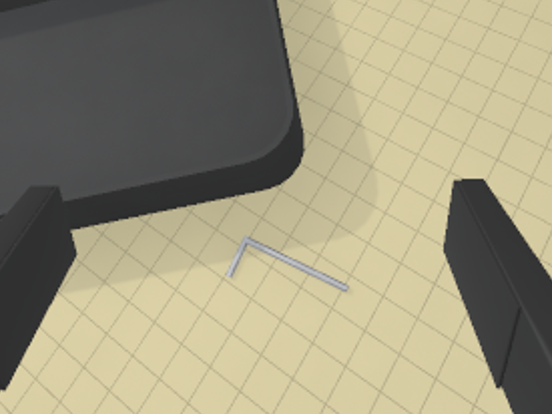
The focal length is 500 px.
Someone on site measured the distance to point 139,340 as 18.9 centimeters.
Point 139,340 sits 18.9 centimeters from the camera.
